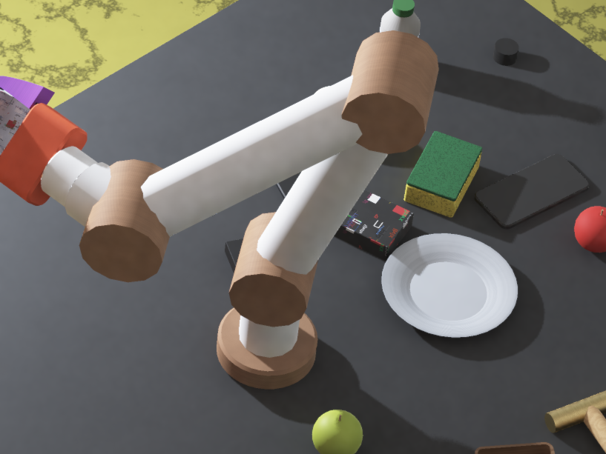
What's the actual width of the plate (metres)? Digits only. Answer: 0.18
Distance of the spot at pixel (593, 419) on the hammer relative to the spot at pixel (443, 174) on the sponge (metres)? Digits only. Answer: 0.44
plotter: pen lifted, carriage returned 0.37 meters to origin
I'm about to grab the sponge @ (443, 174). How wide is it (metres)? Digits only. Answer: 0.08
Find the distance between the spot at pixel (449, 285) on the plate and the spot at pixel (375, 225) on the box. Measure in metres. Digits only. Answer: 0.13
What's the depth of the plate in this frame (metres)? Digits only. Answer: 3.68
